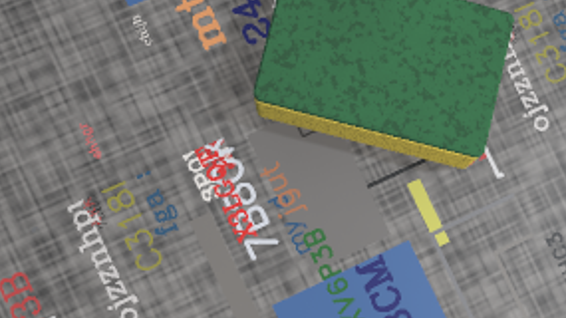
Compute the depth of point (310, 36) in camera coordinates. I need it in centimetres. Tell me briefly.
33.8 centimeters.

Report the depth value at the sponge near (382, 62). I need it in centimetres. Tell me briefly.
About 33.6 centimeters from the camera.

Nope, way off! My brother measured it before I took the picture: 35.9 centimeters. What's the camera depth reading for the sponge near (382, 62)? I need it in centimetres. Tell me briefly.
The answer is 35.9 centimeters.

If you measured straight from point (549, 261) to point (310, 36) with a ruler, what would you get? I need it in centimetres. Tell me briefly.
15.2 centimeters

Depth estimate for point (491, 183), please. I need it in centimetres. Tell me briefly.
That's 38.6 centimeters.

